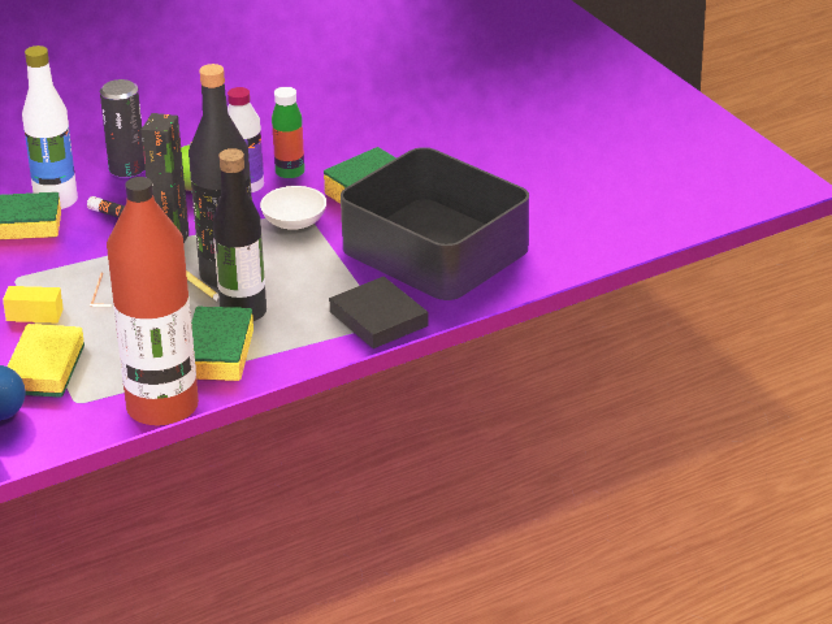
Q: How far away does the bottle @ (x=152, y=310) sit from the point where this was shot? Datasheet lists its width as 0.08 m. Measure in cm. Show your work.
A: Actual size ≈ 8.0 cm (given)
Edge pixels: (113, 305), (188, 296)
Size in the image = √((188 - 113)² + (305 - 296)²) = 76 px
Focal length ≈ 2160 px
Distance = focal length × actual size / size in the image = 2160 × 8.0 / 76 = 227.4 cm
